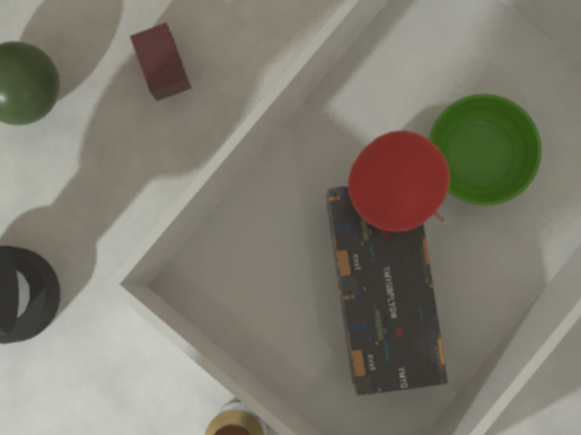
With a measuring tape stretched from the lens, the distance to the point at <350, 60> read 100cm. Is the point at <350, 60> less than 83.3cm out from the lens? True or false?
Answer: False
